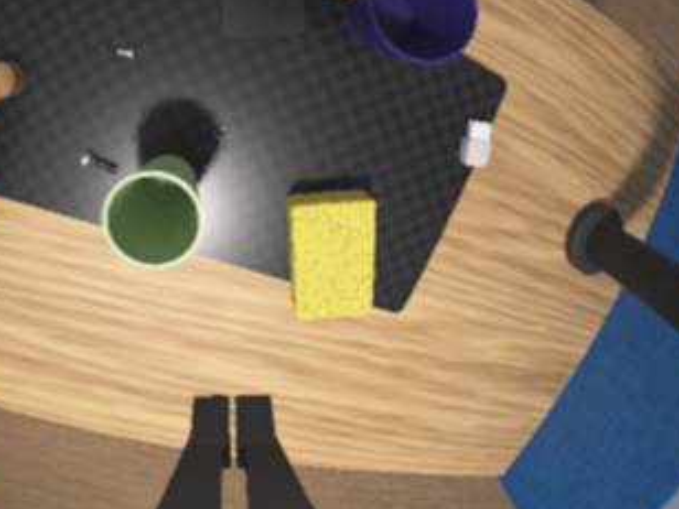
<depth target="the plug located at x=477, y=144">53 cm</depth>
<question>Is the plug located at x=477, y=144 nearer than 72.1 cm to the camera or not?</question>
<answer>Yes.</answer>
